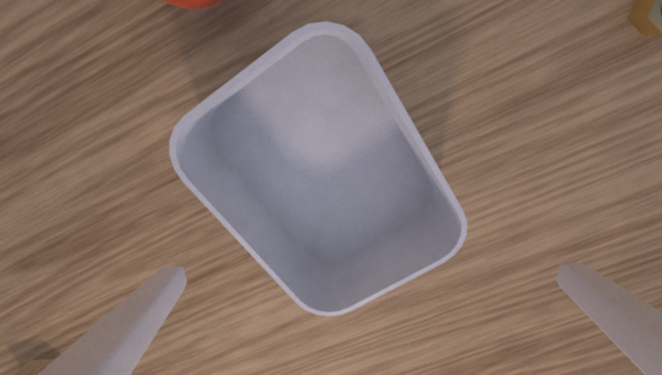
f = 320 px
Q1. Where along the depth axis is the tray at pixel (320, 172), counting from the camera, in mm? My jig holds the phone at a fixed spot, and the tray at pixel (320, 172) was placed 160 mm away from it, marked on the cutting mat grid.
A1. 160 mm

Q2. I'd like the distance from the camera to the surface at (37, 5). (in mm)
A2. about 132 mm

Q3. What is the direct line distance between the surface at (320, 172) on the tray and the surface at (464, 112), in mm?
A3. about 74 mm

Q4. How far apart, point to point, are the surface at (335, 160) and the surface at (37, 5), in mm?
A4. about 139 mm

